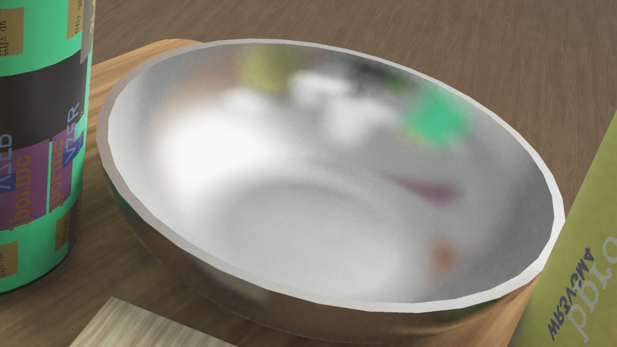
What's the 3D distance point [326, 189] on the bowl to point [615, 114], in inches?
4.7 in.
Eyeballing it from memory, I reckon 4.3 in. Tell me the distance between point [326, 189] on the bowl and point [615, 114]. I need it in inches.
4.7 in.
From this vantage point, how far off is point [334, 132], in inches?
11.6 in.
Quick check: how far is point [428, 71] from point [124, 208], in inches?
77.3 in.
